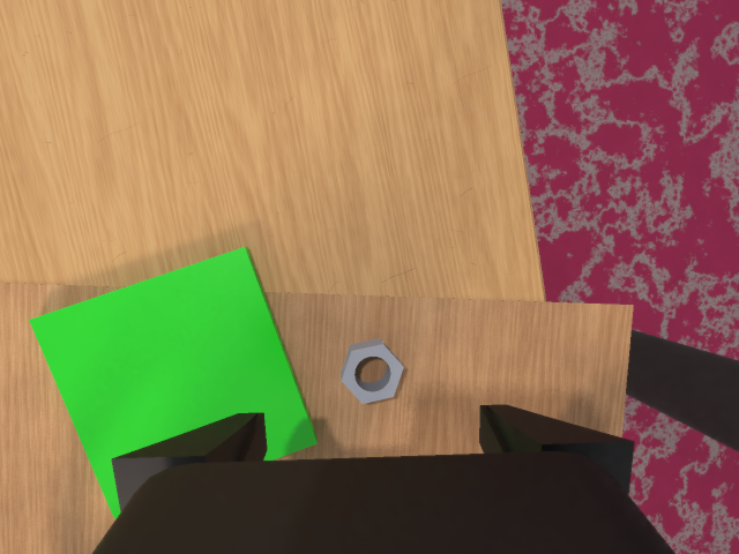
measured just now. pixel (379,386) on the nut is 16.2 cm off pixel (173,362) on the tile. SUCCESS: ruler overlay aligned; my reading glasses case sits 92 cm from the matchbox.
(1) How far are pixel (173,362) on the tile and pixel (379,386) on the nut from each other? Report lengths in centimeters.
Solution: 16.2 centimeters
